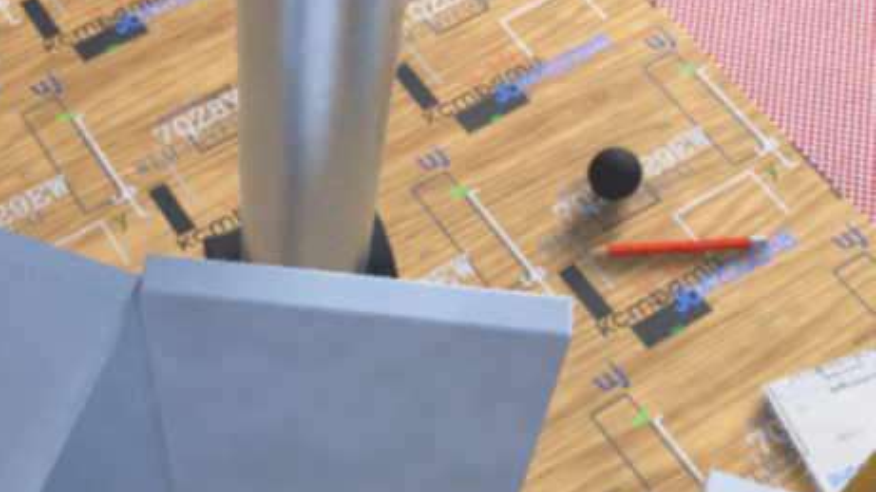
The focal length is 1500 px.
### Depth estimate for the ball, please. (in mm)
approx. 1159 mm

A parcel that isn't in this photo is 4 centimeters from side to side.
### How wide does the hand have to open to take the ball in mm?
approx. 40 mm

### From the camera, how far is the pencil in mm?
approx. 1159 mm

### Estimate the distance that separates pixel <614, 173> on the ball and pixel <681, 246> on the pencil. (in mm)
approx. 76 mm

